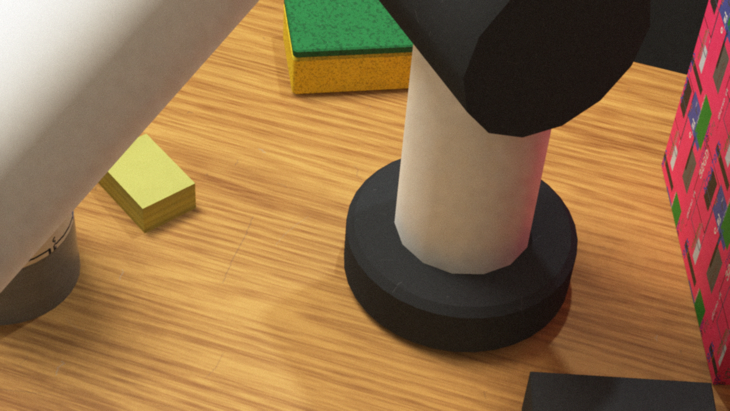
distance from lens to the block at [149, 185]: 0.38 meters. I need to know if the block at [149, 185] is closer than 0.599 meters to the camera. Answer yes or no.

Yes

